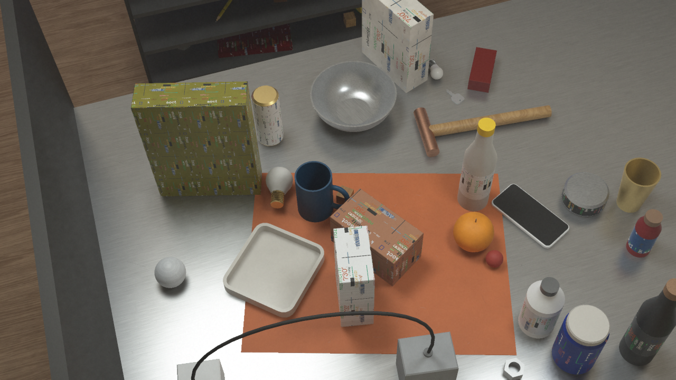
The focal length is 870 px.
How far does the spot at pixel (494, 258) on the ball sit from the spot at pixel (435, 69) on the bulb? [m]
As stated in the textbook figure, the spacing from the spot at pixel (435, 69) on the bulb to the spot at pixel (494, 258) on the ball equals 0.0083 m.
That 0.0083 m doesn't fit this picture. I'd estimate 0.47 m.
